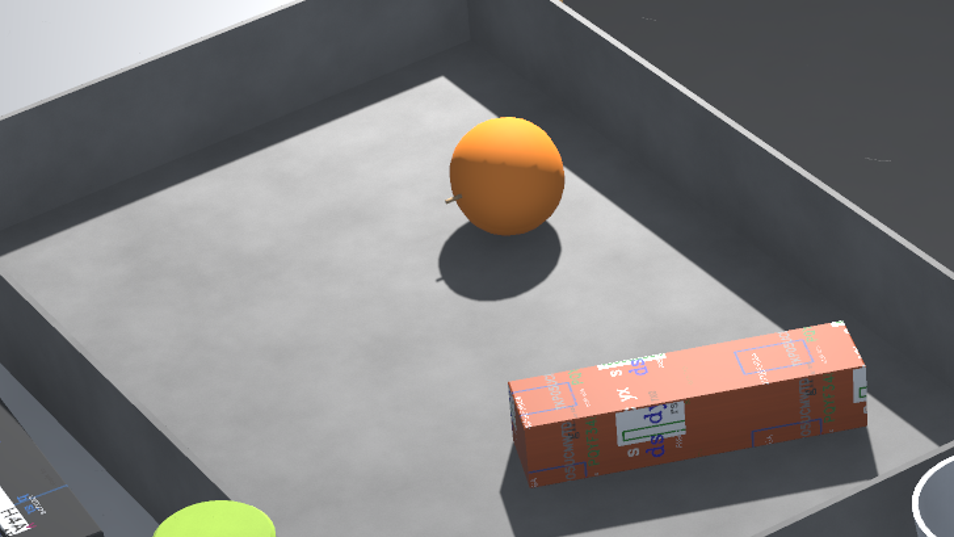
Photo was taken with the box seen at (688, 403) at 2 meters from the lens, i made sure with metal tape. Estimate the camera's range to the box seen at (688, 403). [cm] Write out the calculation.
Distance ≈ 200.0 cm (given)
No estimate is needed, so the answer is 200.0 cm.
